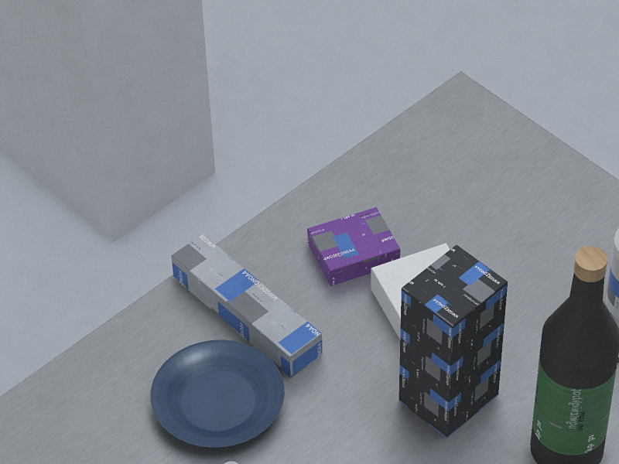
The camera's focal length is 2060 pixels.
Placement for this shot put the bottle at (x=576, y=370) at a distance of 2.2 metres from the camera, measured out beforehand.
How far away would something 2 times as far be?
It works out to 4.4 metres.
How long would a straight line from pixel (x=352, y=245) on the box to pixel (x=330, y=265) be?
It comes to 0.04 metres.
